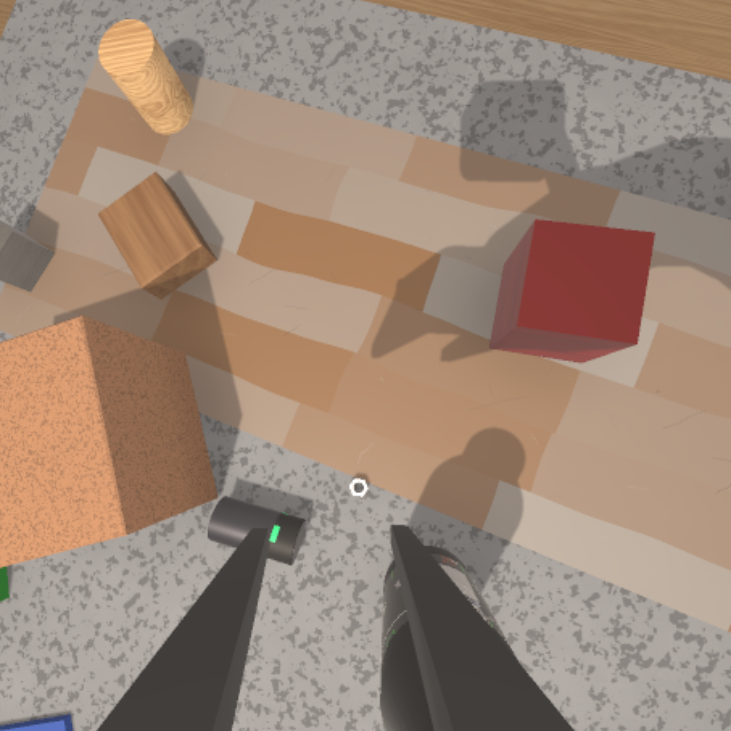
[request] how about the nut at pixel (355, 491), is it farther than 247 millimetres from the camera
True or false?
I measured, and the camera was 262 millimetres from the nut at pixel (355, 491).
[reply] True.
